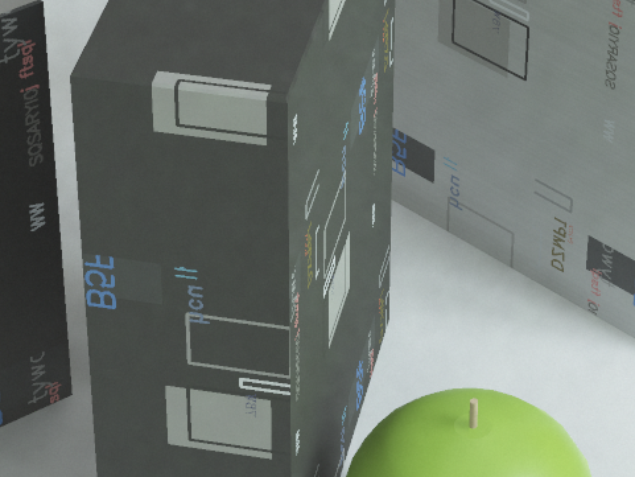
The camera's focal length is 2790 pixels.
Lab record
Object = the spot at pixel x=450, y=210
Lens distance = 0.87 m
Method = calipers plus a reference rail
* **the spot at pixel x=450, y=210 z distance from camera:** 0.87 m
